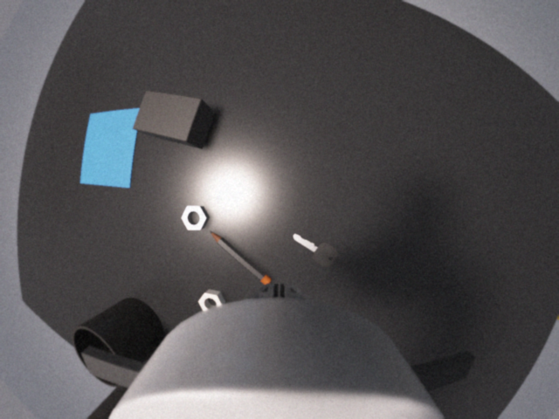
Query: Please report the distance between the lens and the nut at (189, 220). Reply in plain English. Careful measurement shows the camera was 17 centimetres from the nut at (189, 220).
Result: The nut at (189, 220) has a depth from the camera of 17 centimetres.
